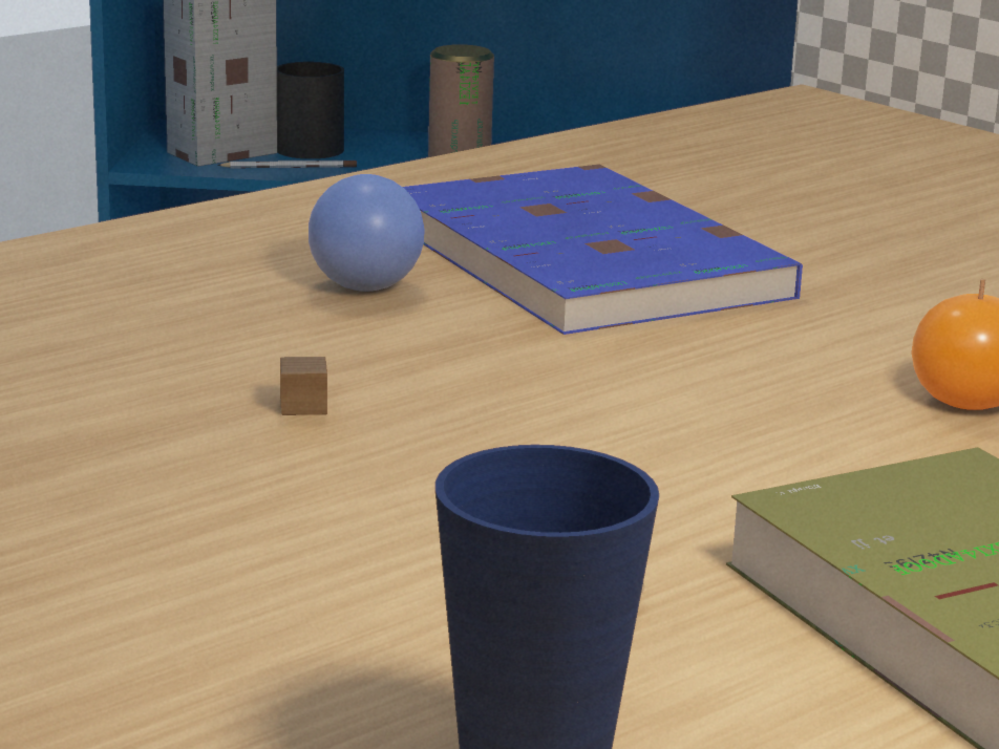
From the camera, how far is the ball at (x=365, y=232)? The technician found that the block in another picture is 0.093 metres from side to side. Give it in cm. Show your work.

True size ~ 6.4 cm
Edges: (309, 232), (423, 232)
Size in pixels = 423 - 309 = 114 px
Focal length ~ 2110 px
Distance from the camera = focal length * true size / size in pixels = 2110 * 6.4 / 114 = 118.5 cm
